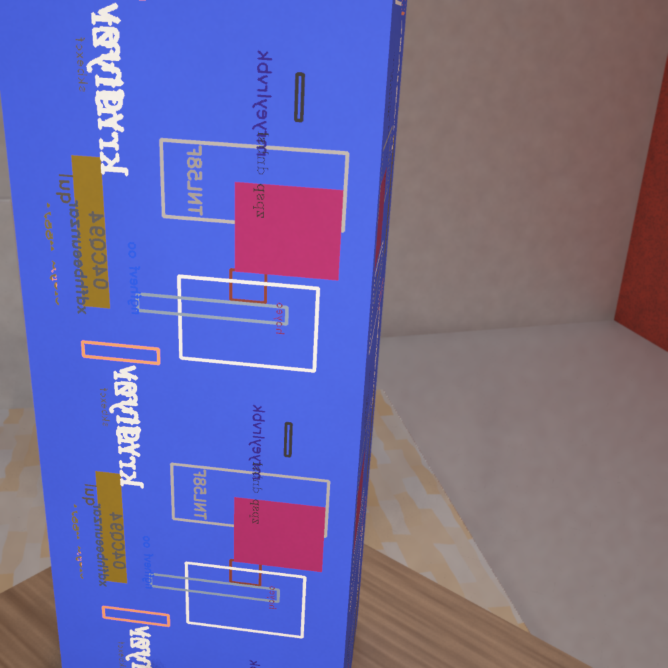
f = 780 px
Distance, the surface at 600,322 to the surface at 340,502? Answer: 3.694 metres
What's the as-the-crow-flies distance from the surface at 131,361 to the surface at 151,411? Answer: 0.012 metres
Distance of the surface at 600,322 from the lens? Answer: 3.643 metres
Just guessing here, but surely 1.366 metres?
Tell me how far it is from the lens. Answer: 3.643 metres
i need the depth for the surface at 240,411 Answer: 0.161 metres
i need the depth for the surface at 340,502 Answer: 0.167 metres
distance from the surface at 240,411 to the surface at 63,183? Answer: 0.056 metres
